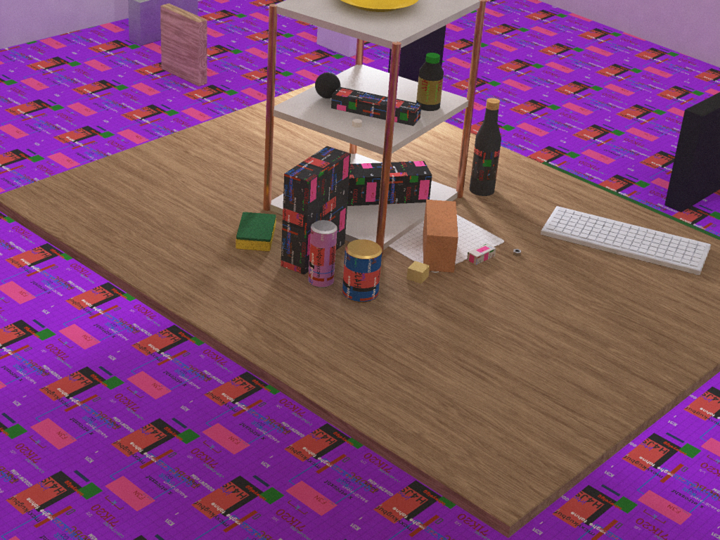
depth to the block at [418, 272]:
2.67 m
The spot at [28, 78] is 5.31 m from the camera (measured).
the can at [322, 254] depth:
2.55 m
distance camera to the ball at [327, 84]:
2.77 m
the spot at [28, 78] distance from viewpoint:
5.31 m
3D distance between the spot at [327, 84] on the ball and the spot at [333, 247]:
0.41 m
